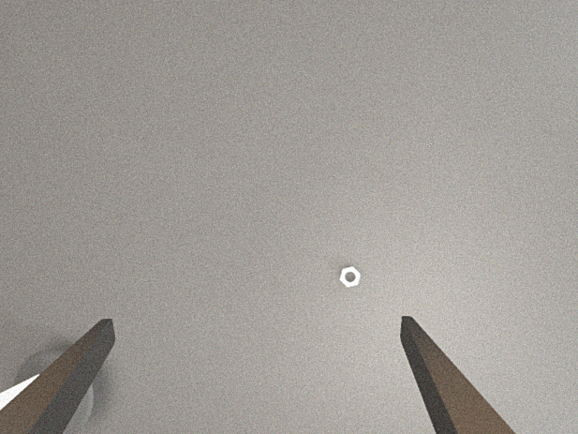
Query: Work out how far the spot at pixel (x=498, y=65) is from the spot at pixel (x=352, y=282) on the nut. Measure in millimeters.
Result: Straight line: 235 millimetres.
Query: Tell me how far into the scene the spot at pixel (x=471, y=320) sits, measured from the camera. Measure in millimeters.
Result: I'd say 398 millimetres.
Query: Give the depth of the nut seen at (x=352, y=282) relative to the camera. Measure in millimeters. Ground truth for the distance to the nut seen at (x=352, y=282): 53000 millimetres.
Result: About 405 millimetres, going by the photo. Is 53000 millimetres a typo?
